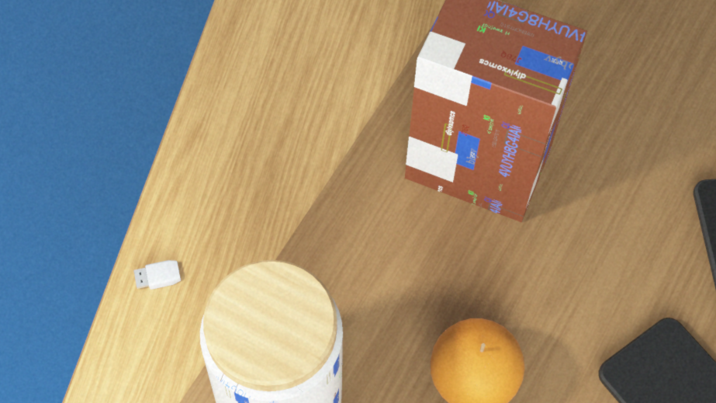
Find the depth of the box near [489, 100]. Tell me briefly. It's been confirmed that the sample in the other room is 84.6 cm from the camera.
The box near [489, 100] is at a depth of 80.4 cm.
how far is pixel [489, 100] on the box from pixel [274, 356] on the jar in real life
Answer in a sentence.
The direct distance between pixel [274, 356] on the jar and pixel [489, 100] on the box works out to 22.3 cm.
